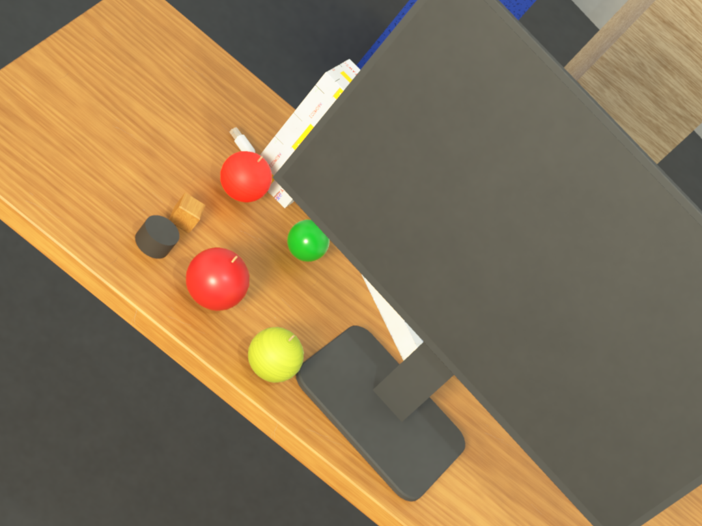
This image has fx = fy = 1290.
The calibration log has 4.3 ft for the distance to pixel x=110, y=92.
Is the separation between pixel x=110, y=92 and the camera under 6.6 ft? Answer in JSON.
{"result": true}

